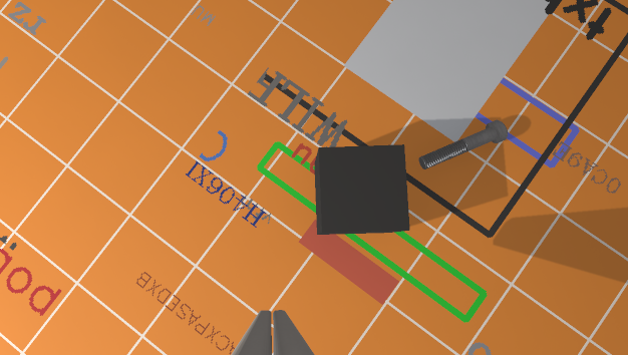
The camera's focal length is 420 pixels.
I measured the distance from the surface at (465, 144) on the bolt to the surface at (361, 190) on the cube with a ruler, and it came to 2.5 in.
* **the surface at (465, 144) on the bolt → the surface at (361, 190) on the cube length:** 2.5 in
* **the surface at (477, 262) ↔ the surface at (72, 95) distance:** 8.4 in
